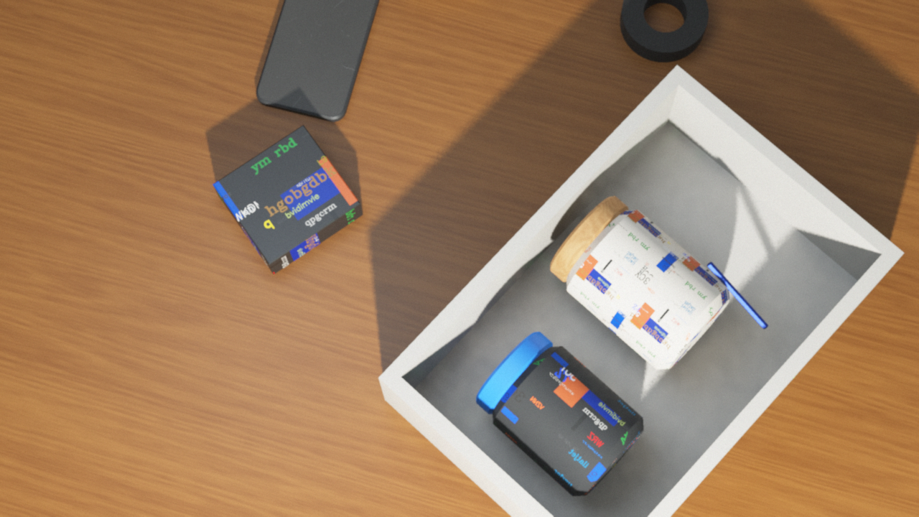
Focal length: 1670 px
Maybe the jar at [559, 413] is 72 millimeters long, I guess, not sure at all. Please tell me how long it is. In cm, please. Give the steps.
Distance ≈ 109.8 cm
Edge pixels: (501, 362), (615, 463)
Size in the image = √((615 - 501)² + (463 - 362)²) = 152 px
Real size = distance × size in the image / focal length = 109.8 × 152 / 1670 = 10.0 cm
